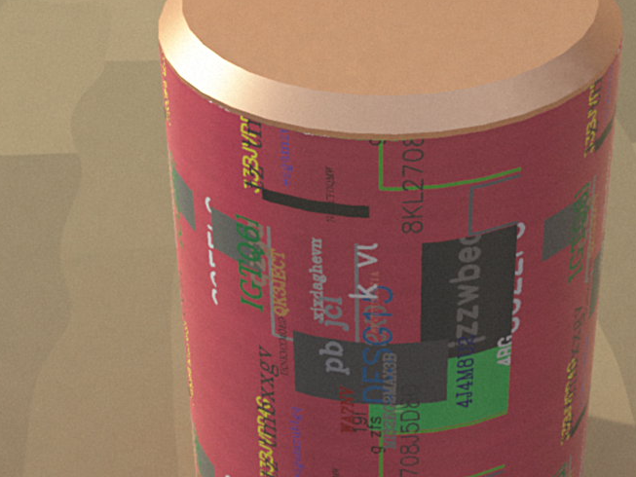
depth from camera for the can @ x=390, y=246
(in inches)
9.6 inches

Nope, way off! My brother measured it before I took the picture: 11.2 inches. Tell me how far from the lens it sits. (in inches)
11.2 inches

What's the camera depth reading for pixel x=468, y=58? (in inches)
11.1 inches

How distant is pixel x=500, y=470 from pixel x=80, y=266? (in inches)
6.8 inches

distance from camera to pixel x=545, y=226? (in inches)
11.6 inches

